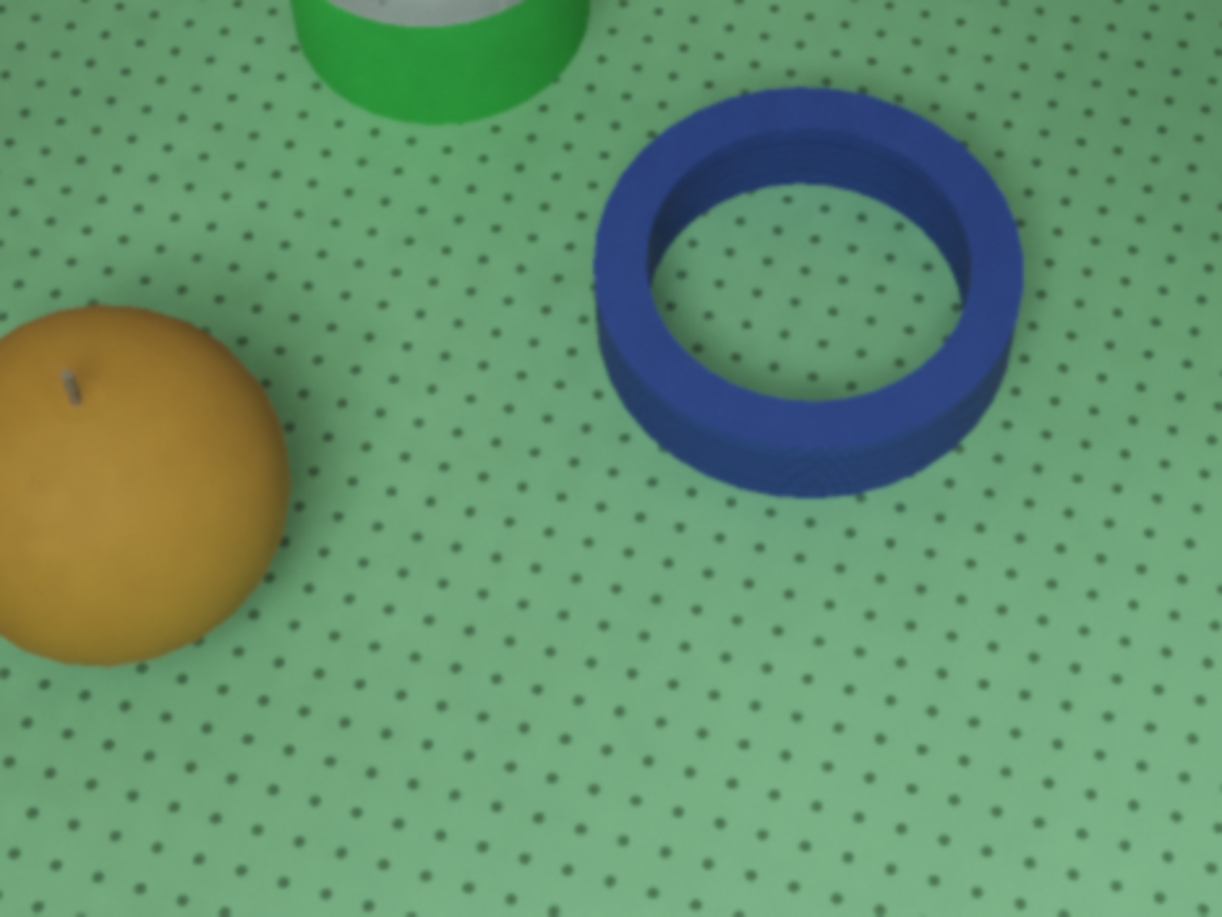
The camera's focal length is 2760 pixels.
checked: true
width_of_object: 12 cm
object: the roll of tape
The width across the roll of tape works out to 12 cm.
